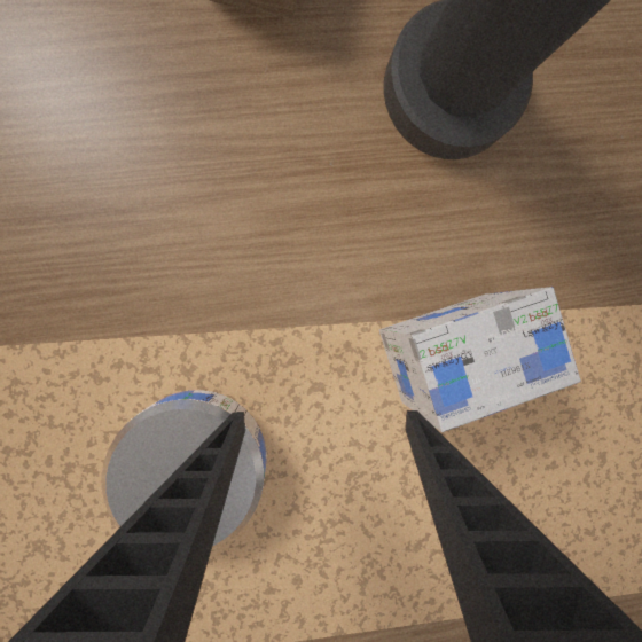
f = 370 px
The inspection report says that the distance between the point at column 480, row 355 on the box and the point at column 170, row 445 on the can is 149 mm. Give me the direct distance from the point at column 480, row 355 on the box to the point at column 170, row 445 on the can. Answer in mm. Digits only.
149
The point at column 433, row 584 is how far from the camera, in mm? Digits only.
222
